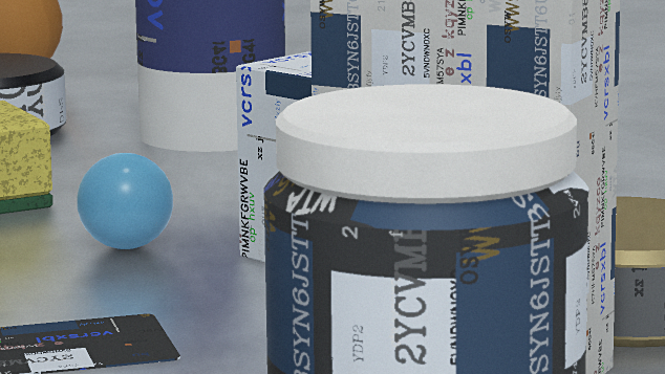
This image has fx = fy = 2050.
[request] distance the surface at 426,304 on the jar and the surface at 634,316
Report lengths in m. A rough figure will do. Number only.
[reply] 0.24
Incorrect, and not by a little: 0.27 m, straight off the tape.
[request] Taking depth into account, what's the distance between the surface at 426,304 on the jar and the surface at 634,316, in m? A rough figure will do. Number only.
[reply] 0.27
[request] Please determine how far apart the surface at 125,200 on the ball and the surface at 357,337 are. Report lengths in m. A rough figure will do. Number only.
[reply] 0.39
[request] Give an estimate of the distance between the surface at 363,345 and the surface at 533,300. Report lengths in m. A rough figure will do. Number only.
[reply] 0.05
